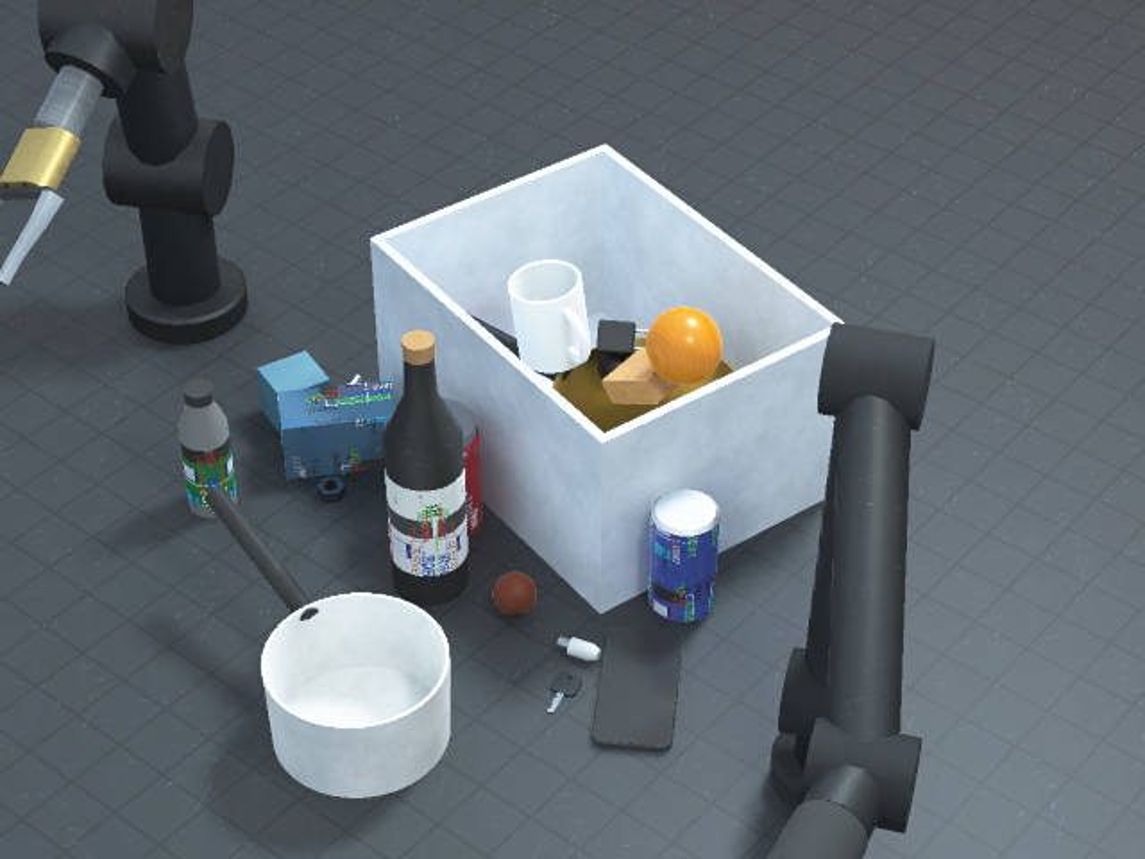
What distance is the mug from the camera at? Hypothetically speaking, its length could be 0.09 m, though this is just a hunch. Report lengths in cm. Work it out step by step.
Physical size ≈ 11.4 cm
Edges: (541, 261), (559, 371)
Apparent size = √((559 - 541)² + (371 - 261)²) = 111 px
Focal length ≈ 2360 px
Distance from the camera = focal length × physical size / apparent size = 2360 × 11.4 / 111 = 242.4 cm
